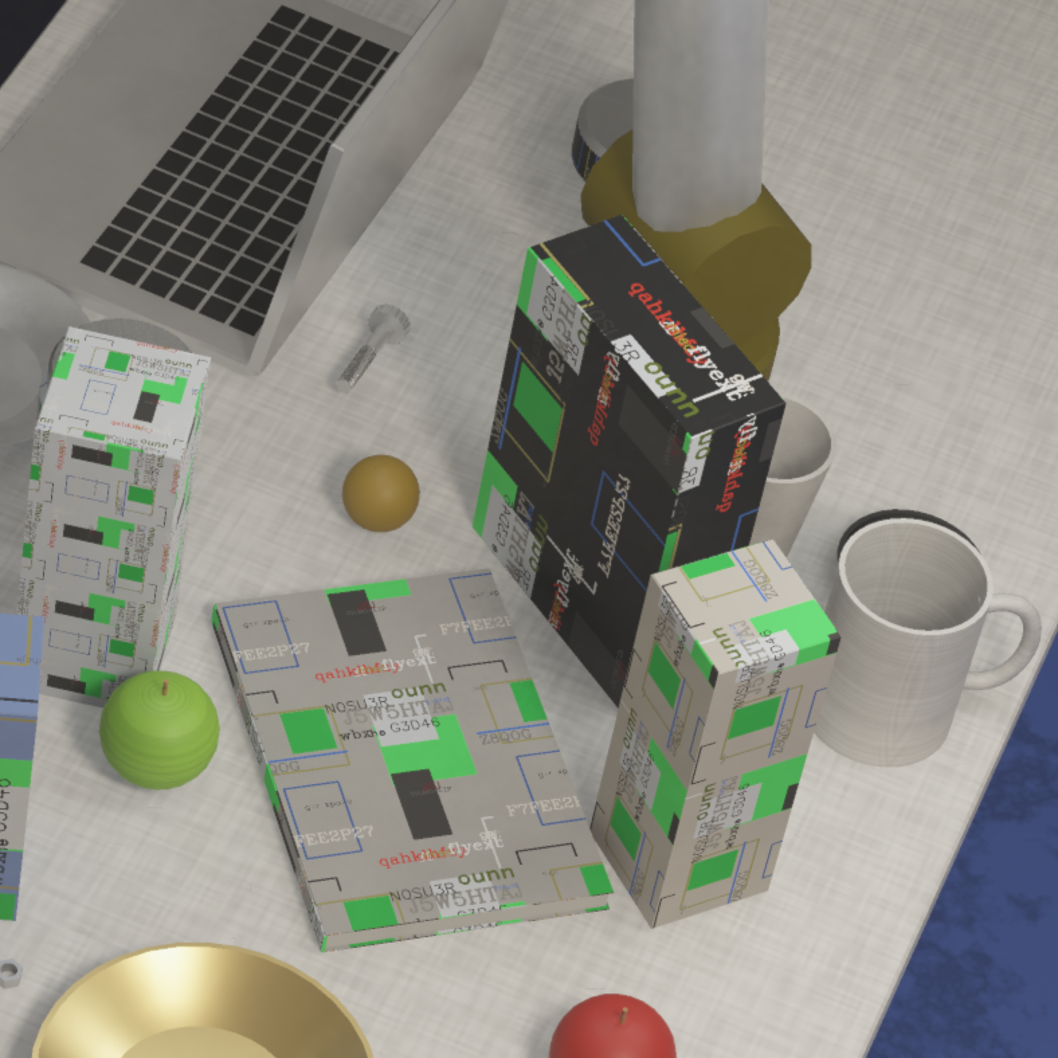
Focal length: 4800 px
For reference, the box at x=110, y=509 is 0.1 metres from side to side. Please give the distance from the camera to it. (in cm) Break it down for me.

True size = 10.0 cm (given)
Endpoints: (28, 509), (187, 531)
Apparent size = sqrt((187 - 28)^2 + (531 - 509)^2) = 161 px
Depth = focal length * true size / apparent size = 4800 * 10.0 / 161 = 298.1 cm
